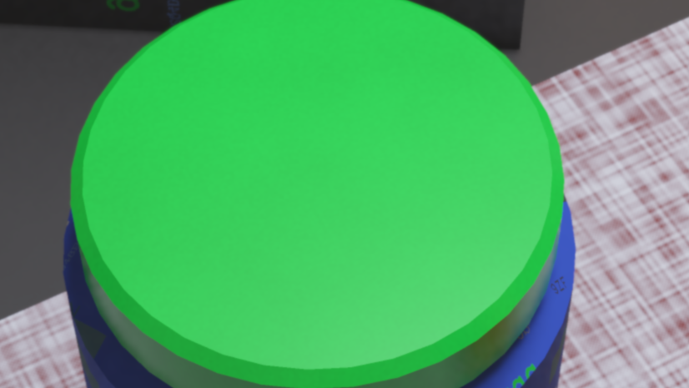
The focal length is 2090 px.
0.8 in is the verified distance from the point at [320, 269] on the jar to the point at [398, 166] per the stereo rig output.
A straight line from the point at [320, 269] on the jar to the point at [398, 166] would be 0.8 in long.
